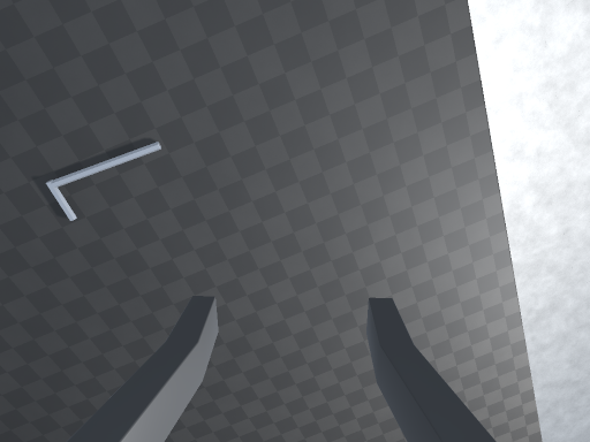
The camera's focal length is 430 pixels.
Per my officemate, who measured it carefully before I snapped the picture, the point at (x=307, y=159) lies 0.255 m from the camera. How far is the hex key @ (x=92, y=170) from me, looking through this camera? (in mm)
237 millimetres
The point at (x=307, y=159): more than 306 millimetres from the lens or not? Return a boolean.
False
